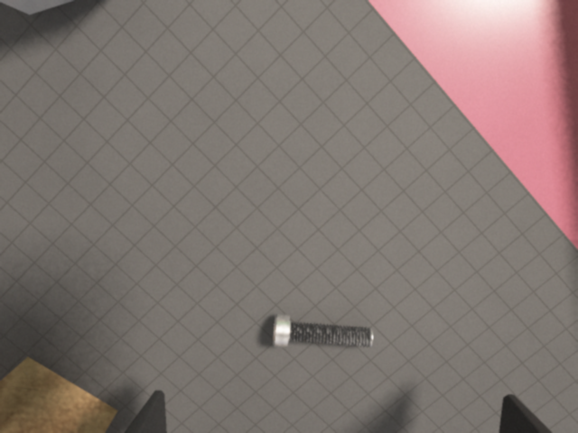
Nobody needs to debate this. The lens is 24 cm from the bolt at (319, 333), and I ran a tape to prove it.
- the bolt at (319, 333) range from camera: 24 cm
